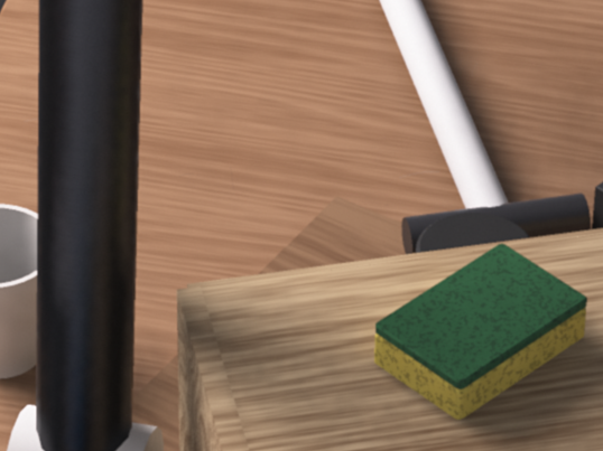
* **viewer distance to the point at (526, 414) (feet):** 5.1
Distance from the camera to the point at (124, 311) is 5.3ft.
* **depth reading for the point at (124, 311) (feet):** 5.3
